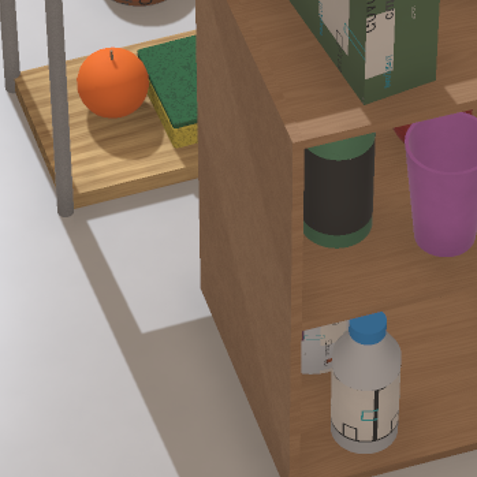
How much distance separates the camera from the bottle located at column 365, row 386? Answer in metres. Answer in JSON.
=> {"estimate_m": 2.81}
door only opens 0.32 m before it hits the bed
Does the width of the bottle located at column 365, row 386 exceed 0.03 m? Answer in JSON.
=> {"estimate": true}
